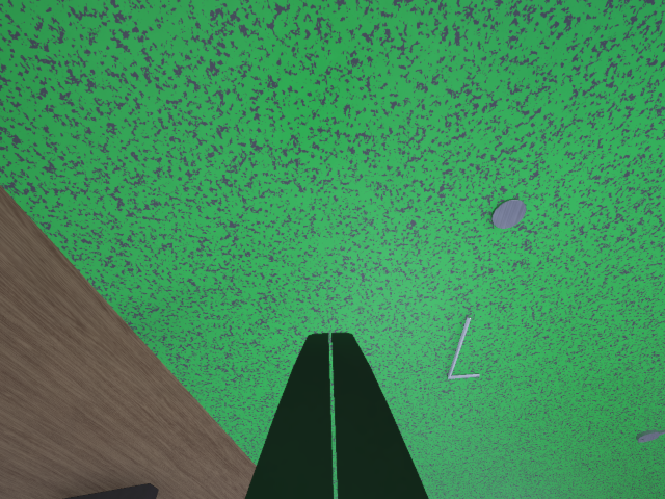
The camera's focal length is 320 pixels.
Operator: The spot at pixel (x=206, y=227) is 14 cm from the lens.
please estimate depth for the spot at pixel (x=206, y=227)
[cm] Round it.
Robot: 14 cm
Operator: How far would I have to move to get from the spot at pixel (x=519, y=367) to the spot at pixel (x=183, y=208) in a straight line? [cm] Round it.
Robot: 23 cm
